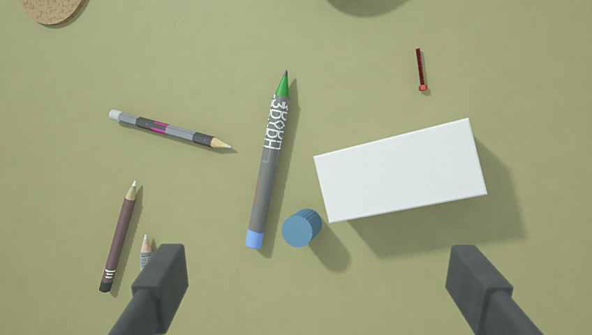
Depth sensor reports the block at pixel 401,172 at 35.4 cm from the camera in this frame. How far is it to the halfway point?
17.7 cm.
